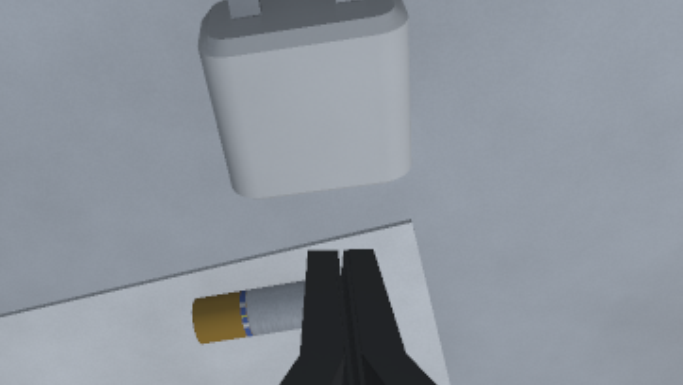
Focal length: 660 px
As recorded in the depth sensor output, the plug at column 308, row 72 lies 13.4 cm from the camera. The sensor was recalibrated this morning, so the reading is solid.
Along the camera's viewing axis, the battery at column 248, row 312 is 19.7 cm out.
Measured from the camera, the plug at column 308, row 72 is 13.4 cm away.
